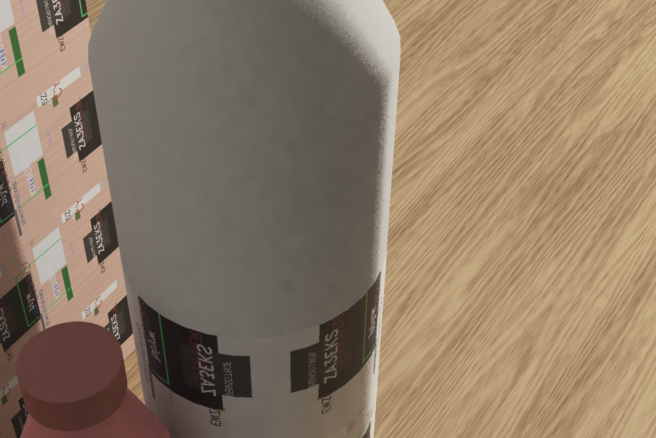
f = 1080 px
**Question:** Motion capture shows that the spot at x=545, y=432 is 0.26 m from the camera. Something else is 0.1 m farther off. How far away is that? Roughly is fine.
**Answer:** That would be 0.36 m.

